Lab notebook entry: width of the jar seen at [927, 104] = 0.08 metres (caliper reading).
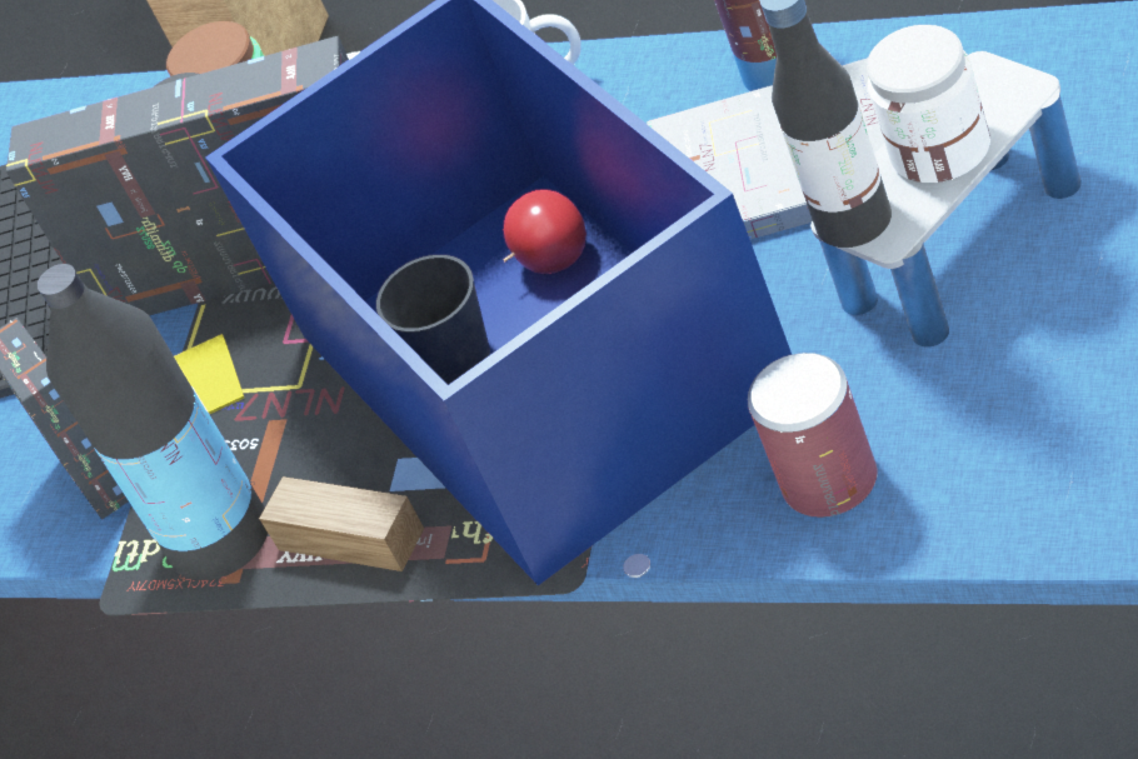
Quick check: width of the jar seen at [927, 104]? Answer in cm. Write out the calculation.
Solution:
Real size = 8.0 cm (your figure)
There's nothing to calculate: the width is 8.0 cm.
